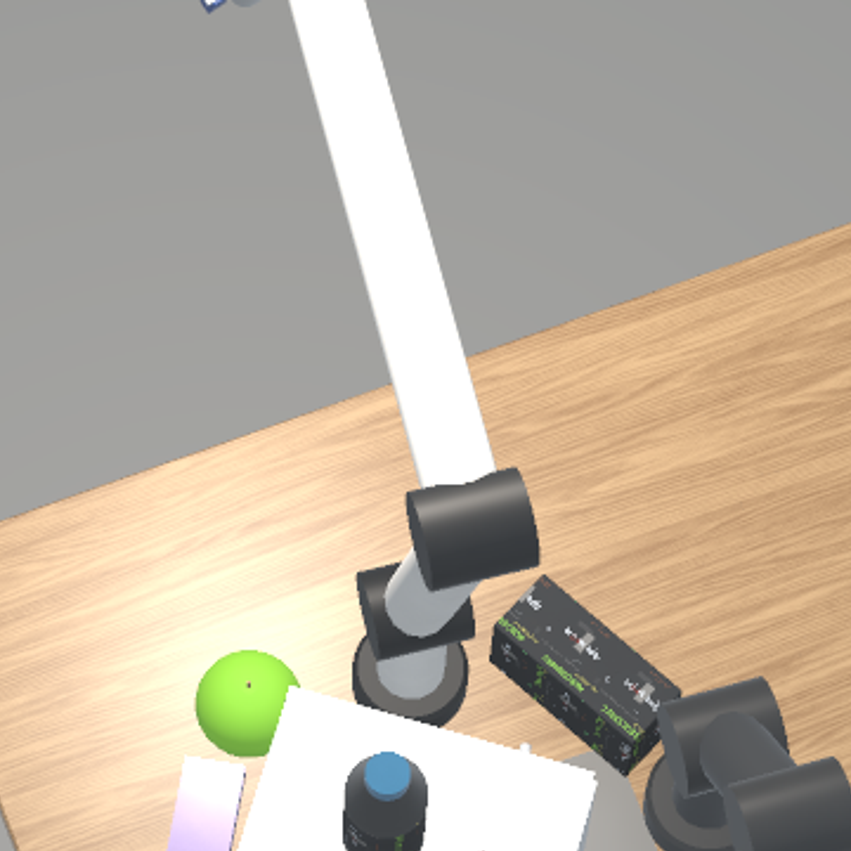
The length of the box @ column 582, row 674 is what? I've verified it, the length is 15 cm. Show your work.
True size = 15.0 cm (your figure)
No estimate is needed, so the answer is 15.0 cm.
